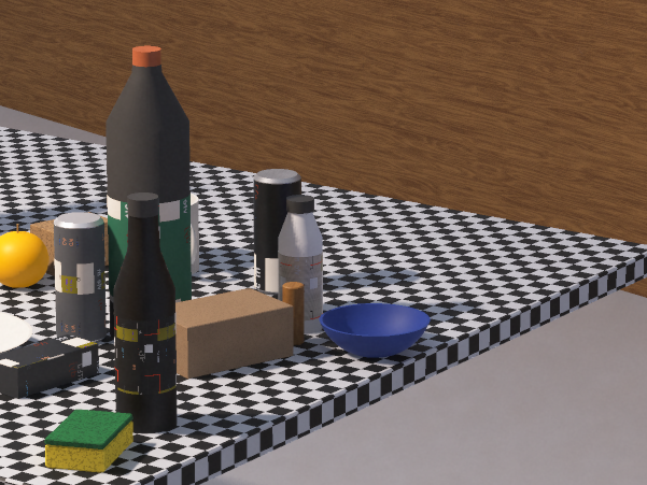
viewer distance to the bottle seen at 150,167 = 3.28 m
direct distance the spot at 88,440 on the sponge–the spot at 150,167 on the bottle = 0.42 m
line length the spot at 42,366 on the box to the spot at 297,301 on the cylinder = 0.3 m
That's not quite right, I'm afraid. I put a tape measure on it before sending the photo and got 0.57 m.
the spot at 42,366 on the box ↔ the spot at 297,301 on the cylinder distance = 0.57 m
